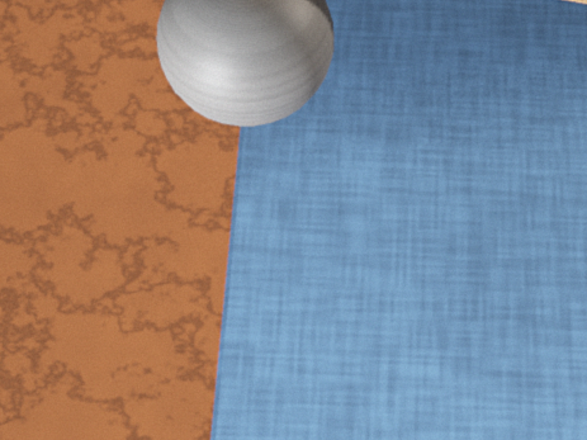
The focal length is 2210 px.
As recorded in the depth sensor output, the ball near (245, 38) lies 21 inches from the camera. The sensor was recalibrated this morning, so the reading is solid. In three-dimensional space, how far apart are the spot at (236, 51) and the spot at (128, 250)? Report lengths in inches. 66.8
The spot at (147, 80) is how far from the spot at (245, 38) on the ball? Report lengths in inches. 72.4
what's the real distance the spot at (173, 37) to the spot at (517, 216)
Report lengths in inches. 19.4
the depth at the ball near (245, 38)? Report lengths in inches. 21
